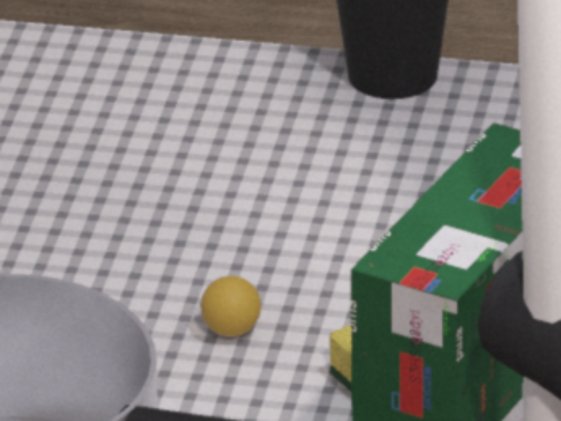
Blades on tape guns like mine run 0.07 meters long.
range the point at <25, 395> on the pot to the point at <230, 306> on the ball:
0.13 meters
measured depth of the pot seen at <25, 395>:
2.64 meters
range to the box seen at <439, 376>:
2.44 meters
